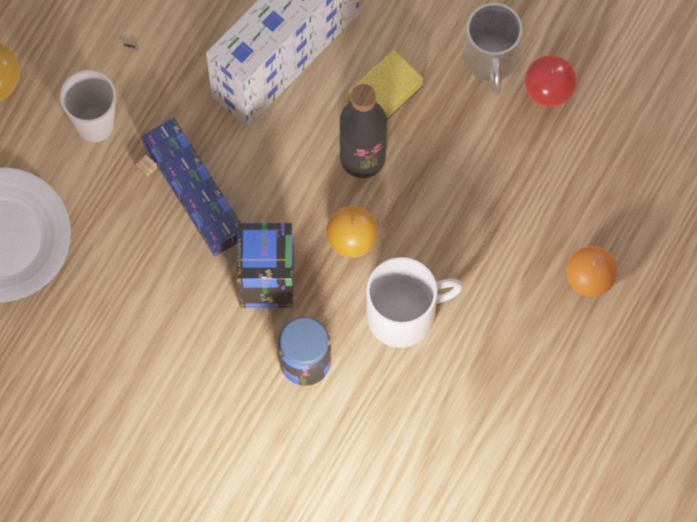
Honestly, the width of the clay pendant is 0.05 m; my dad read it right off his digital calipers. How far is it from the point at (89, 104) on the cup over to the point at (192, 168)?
I get 0.17 m.
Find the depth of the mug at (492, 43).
Looks like 4.08 m.
